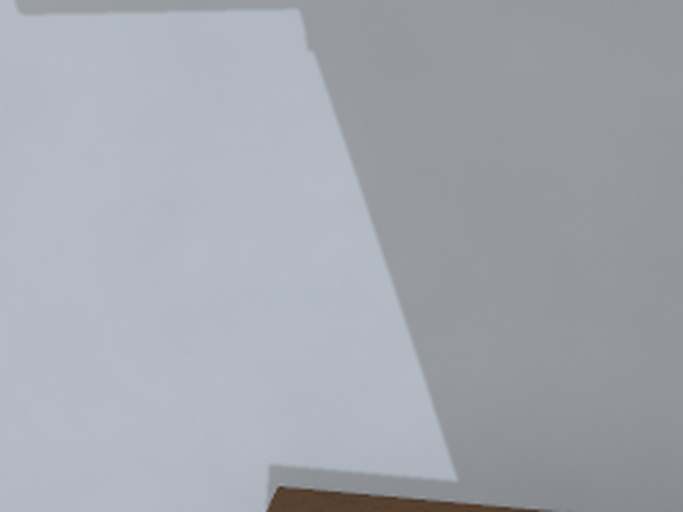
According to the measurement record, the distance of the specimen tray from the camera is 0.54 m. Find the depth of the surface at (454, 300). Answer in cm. 32.7
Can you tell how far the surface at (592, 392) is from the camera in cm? 32.7
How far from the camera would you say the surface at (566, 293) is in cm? 32.5
